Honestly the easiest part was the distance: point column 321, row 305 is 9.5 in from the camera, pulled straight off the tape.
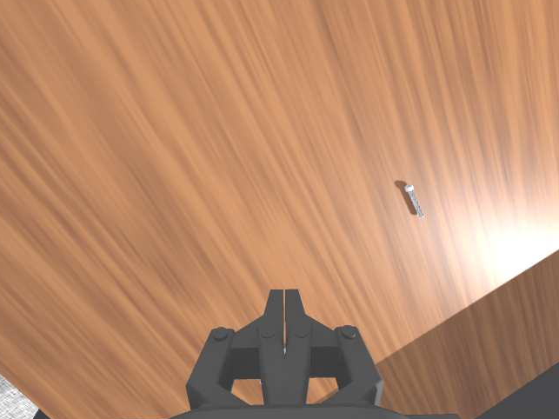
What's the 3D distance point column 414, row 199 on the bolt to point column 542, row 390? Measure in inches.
roughly 21.7 in
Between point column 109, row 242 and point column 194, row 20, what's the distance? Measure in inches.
roughly 5.7 in
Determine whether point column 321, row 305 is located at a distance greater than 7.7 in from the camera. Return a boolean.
true
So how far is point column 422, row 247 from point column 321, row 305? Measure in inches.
roughly 3.9 in
